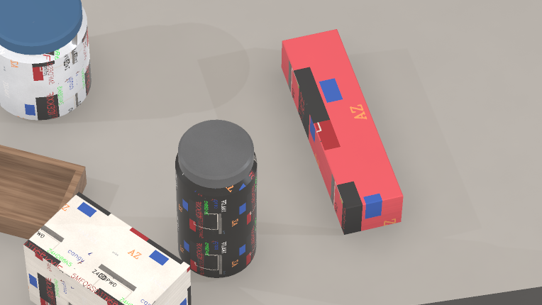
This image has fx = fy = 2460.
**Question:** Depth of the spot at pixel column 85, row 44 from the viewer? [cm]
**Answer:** 205 cm

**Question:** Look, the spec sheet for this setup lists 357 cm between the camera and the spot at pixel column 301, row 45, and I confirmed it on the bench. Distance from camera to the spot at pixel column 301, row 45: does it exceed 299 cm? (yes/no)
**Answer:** yes

